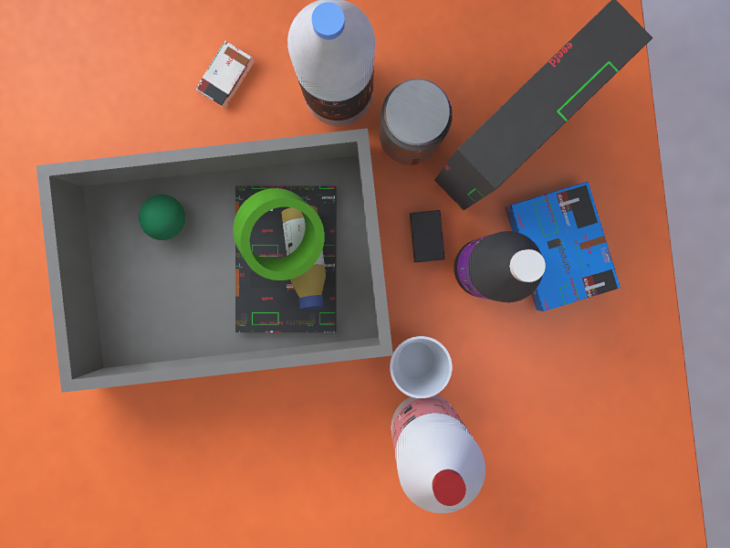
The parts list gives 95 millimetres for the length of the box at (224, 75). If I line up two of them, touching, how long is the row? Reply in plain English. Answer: It works out to 190 millimetres.
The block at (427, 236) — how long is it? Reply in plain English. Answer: It's 83 millimetres long.
